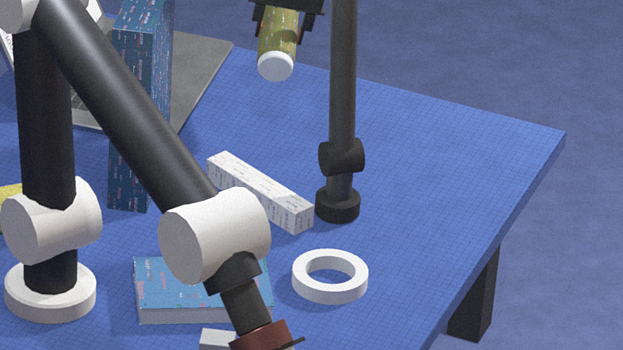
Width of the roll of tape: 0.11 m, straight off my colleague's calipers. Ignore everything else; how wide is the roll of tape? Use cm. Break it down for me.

True span: about 11.0 cm, as given
Answer: 11.0 cm
